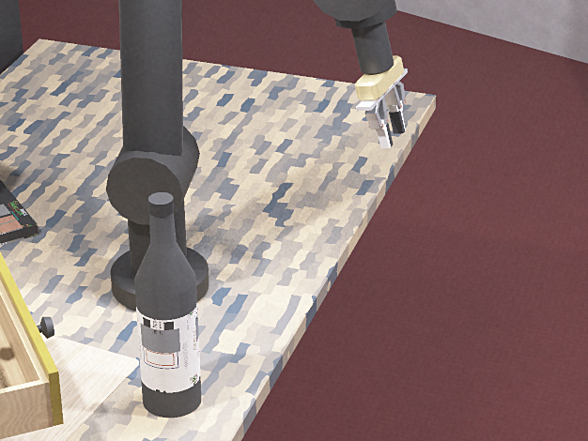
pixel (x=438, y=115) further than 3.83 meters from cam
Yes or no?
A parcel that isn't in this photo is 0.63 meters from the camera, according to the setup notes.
yes
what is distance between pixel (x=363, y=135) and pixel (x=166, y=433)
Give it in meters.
0.83 meters
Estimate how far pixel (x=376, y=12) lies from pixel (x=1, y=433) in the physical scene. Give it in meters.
0.69 meters
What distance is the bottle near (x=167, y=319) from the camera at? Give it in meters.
2.14 meters
